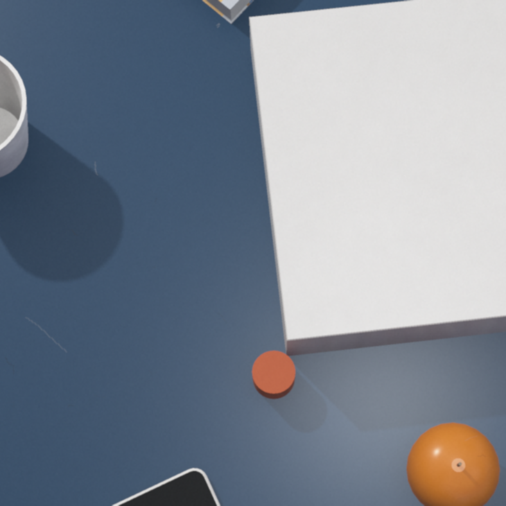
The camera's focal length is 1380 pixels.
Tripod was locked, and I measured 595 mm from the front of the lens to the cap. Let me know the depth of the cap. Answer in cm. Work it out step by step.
Distance from the camera = 59.5 cm (from the question)
No estimate is needed, so the answer is 59.5 cm.
